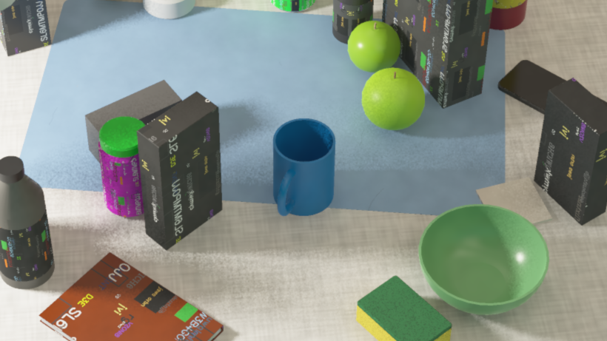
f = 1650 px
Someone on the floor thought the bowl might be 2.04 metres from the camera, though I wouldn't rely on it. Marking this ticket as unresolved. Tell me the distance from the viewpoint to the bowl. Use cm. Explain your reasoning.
Real size ≈ 15.0 cm
Opposite edges: (419, 259), (548, 259)
Apparent size = 548 - 419 = 129 px
Depth = focal length × real size / apparent size = 1650 × 15.0 / 129 = 191.9 cm
